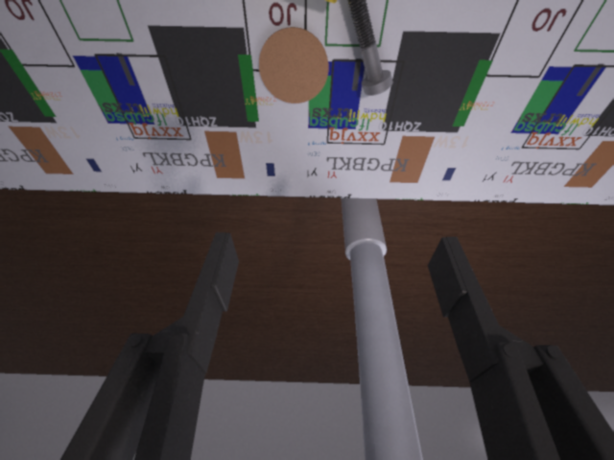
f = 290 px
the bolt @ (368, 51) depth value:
34.5 cm.
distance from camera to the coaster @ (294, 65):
38.1 cm.
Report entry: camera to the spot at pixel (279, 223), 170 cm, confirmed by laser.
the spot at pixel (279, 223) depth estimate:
170 cm.
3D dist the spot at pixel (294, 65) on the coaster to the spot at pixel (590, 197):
58.7 cm.
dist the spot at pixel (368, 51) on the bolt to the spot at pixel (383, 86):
4.4 cm.
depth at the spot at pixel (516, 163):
48.8 cm.
